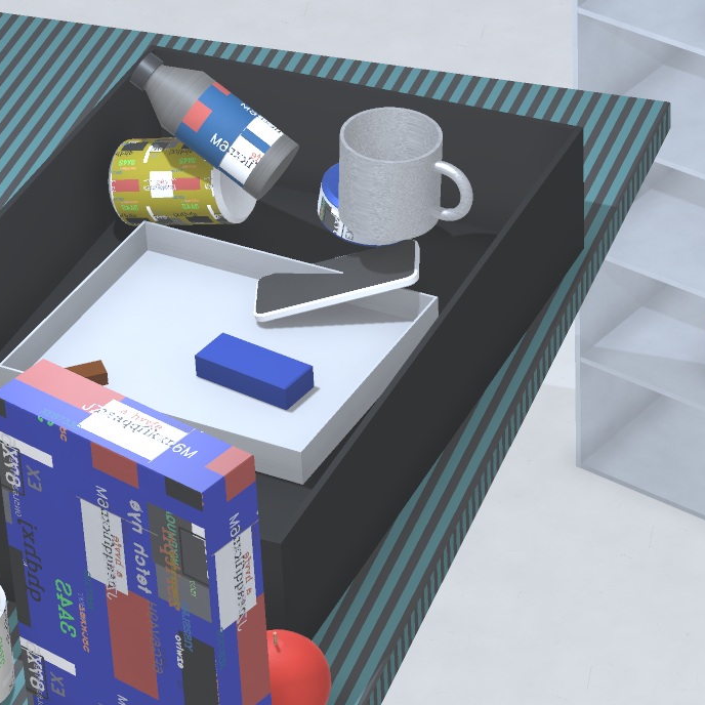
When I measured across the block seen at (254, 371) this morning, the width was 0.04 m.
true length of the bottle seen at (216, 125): 0.14 m.
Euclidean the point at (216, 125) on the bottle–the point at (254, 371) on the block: 0.21 m.
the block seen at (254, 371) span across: 0.04 m.
